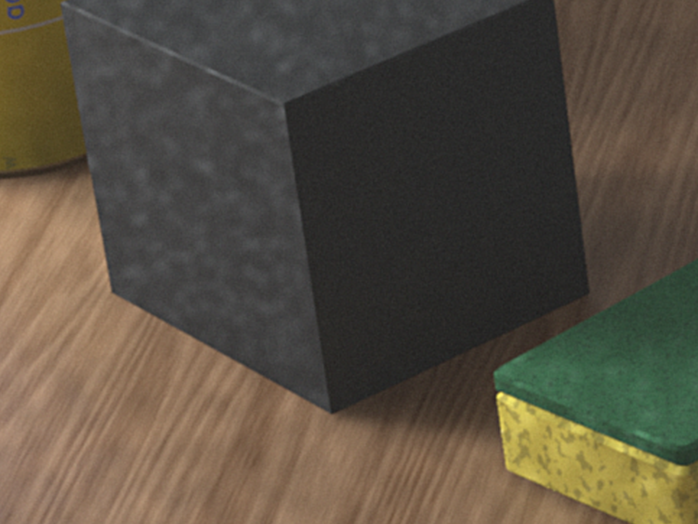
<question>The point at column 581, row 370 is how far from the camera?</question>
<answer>Approximately 42.5 inches.</answer>
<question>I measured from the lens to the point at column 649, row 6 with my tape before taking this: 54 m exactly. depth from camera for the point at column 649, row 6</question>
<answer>That 54 m doesn't fit this picture. I'd estimate 53.6 inches.</answer>
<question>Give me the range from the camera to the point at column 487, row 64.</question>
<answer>Approximately 44.7 inches.</answer>
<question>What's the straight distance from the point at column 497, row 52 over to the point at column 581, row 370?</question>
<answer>Approximately 4.1 inches.</answer>
